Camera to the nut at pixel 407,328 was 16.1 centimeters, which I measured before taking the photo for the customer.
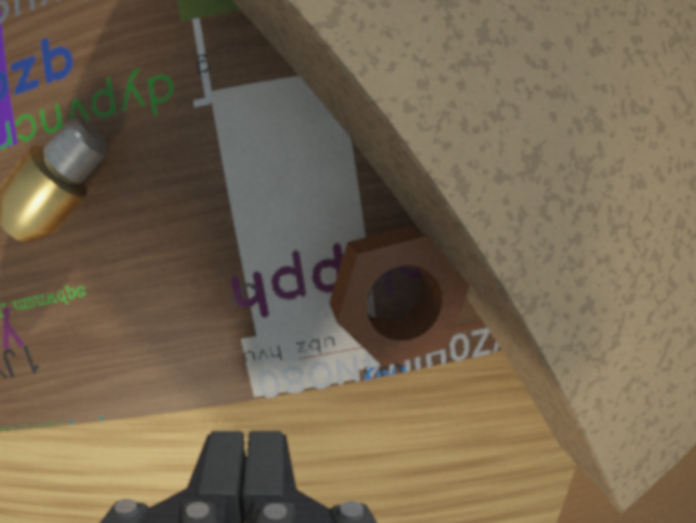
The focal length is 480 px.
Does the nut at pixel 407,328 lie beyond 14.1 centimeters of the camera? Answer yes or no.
Yes

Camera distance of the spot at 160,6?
Around 13.4 centimeters

